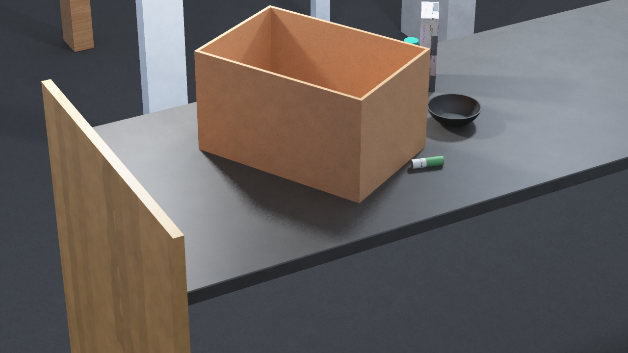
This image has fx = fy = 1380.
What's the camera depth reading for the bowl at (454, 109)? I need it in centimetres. About 294 cm from the camera.
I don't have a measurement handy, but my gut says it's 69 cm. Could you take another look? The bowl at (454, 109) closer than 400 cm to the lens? yes
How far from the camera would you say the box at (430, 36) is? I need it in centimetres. Roughly 296 cm from the viewpoint.
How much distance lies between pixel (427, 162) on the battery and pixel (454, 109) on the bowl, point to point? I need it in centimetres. Just about 24 cm.
